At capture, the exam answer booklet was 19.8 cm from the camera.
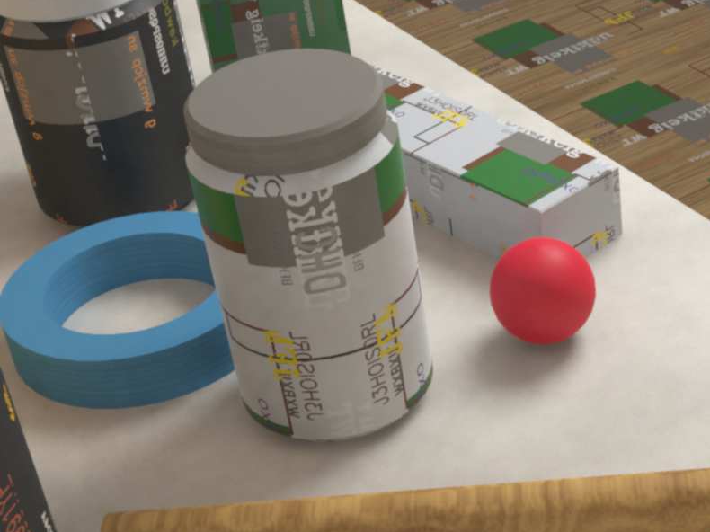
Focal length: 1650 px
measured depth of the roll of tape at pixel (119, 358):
64.3 cm.
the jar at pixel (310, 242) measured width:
7.4 cm.
